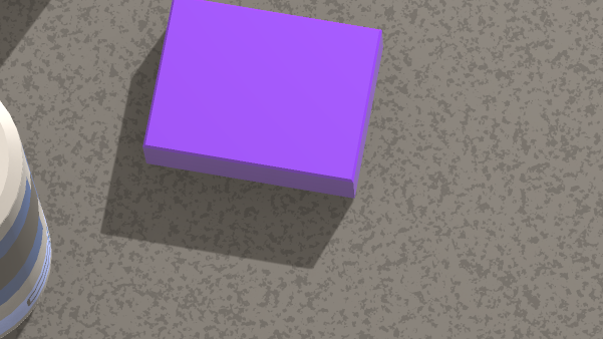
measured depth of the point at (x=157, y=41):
1.76 m
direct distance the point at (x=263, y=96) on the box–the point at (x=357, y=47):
0.04 m
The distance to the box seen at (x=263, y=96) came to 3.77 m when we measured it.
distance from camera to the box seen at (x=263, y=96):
3.77 m
